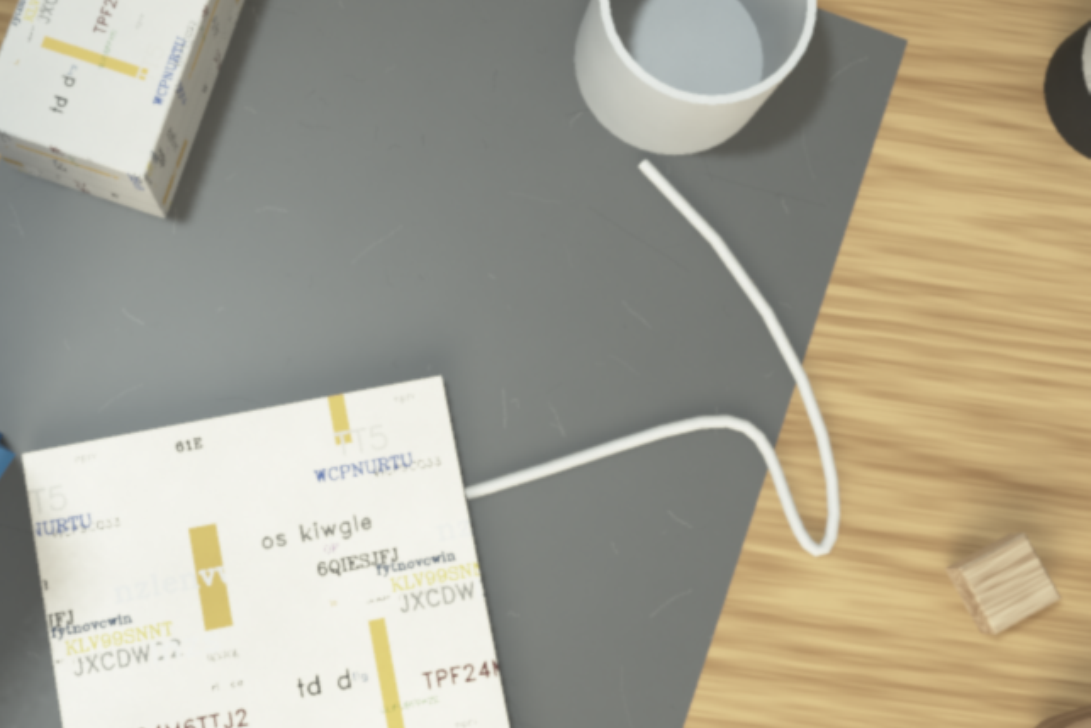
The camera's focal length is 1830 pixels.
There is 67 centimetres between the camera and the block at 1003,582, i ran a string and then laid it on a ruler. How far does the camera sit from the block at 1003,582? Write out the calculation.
Distance: about 67.0 cm (given)
So the depth is 67.0 cm.
